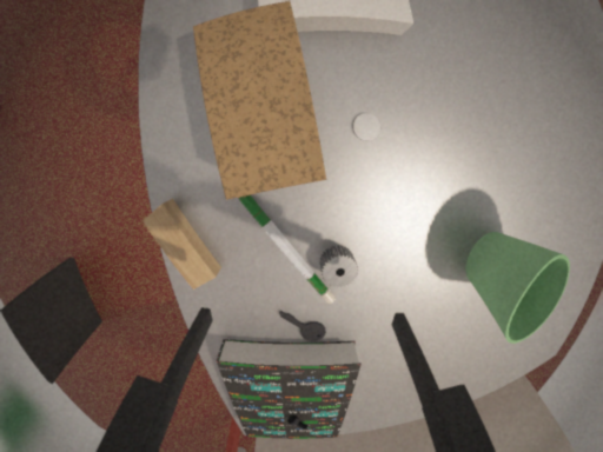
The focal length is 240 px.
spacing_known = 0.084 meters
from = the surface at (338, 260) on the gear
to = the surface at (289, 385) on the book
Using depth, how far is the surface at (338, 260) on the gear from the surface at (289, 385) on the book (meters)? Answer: 0.084 meters
